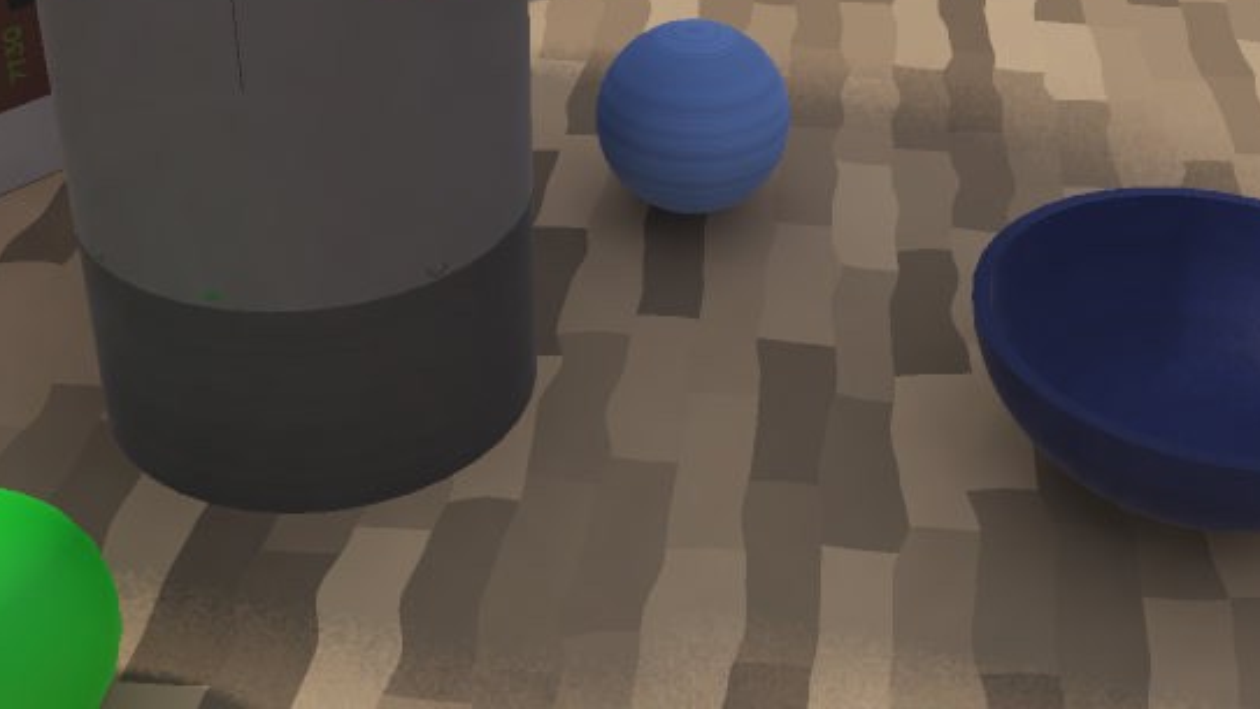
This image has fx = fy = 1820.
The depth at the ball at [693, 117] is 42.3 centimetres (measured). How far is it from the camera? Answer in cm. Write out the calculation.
Distance ≈ 42.3 cm, as given
No estimate is needed, so the answer is 42.3 cm.
